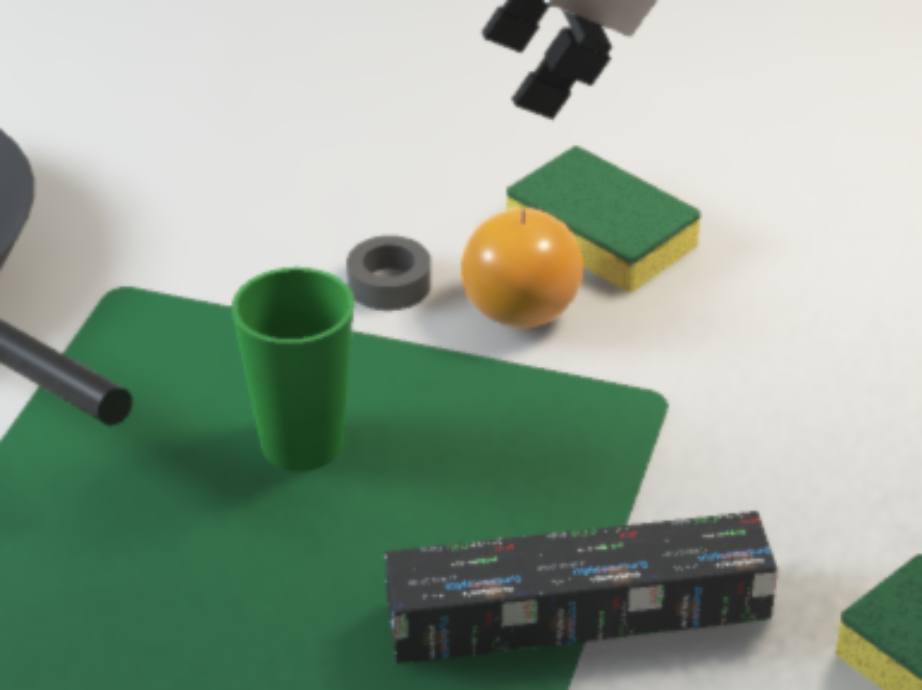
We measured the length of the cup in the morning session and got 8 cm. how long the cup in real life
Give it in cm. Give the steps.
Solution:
True size = 8.0 cm (given)
Answer: 8.0 cm
